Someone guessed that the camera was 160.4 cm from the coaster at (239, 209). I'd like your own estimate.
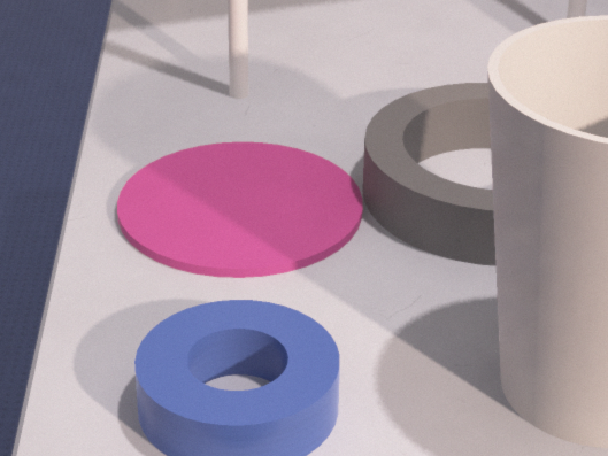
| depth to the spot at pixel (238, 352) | 45.9 cm |
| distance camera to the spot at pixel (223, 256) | 51.7 cm |
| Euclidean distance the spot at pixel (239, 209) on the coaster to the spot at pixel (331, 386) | 13.3 cm |
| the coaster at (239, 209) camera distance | 54.5 cm |
